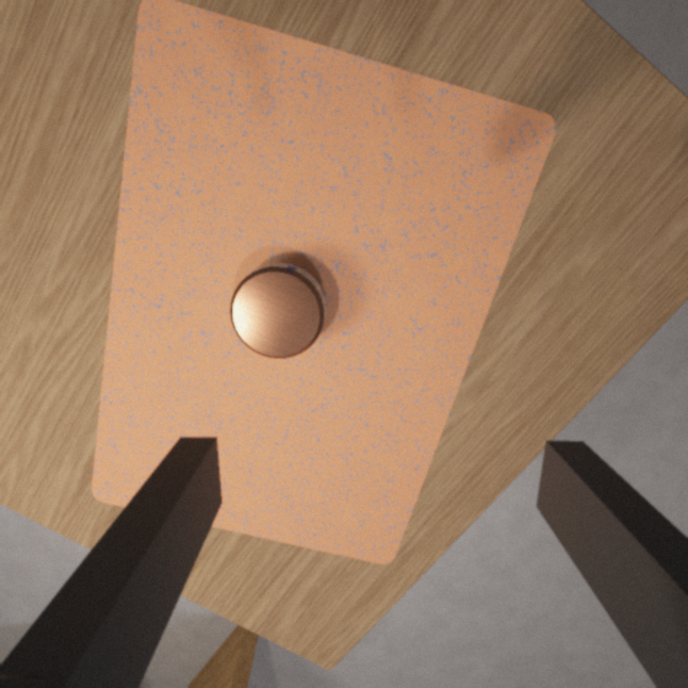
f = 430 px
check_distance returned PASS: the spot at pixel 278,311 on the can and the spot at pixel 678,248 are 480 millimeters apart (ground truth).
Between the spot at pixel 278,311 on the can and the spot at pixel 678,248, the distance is 480 millimeters.
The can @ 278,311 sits 490 millimeters from the camera.
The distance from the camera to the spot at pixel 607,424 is 1467 millimeters.
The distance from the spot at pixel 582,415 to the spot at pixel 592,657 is 1154 millimeters.
